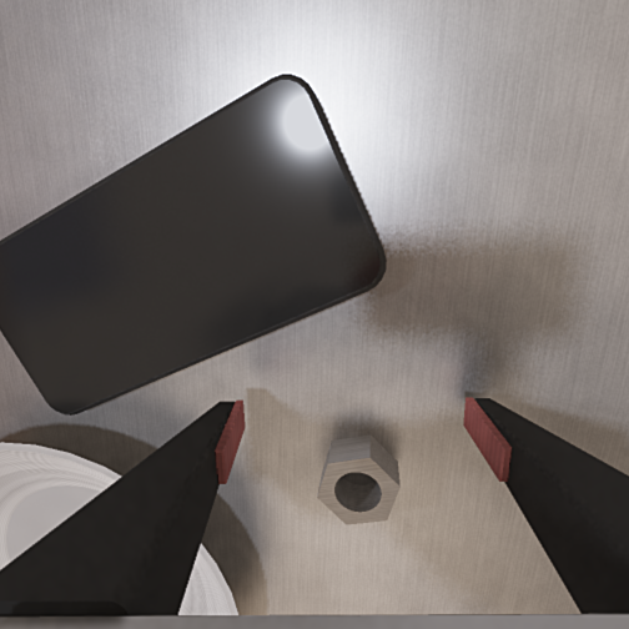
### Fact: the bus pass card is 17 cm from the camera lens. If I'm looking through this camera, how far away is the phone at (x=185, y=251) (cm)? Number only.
12.6

